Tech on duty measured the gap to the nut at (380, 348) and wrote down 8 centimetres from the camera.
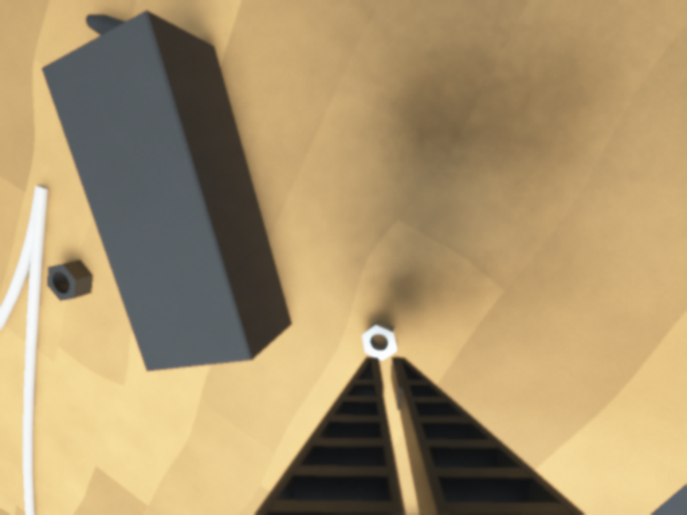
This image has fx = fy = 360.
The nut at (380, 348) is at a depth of 8 centimetres.
